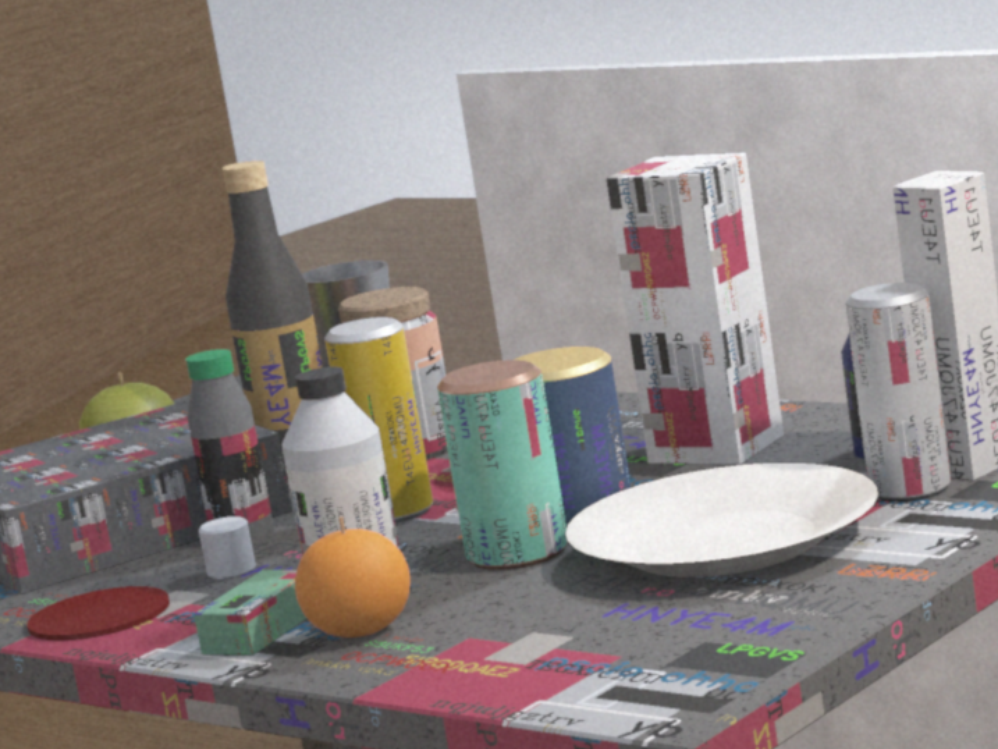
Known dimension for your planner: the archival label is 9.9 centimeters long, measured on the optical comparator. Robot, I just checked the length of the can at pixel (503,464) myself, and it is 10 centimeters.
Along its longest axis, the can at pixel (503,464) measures 10 centimeters.
